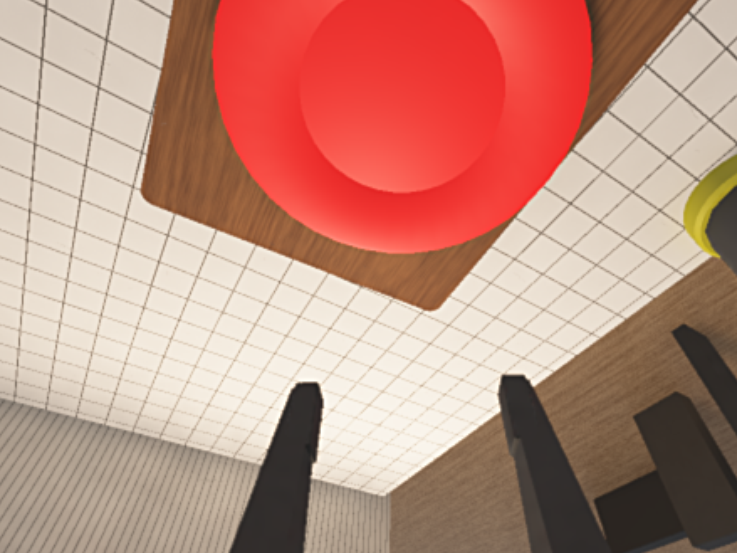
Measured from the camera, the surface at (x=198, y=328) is 443 mm away.
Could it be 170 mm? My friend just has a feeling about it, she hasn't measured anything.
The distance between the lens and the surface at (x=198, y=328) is 443 mm.
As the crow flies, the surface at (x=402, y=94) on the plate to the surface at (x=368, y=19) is 47 mm.
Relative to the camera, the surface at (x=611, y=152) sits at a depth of 296 mm.
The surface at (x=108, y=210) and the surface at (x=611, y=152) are 383 mm apart.
